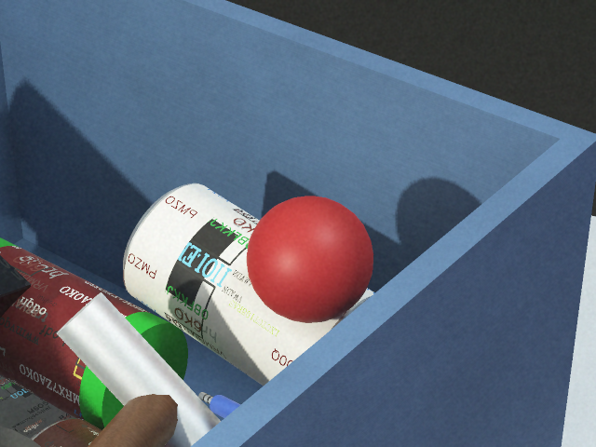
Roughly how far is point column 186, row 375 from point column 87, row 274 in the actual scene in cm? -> Approximately 11.9 cm
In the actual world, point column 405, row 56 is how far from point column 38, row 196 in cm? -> Approximately 176.1 cm
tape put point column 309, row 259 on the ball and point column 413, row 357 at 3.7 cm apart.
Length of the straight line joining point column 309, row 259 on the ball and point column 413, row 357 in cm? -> 3.7 cm
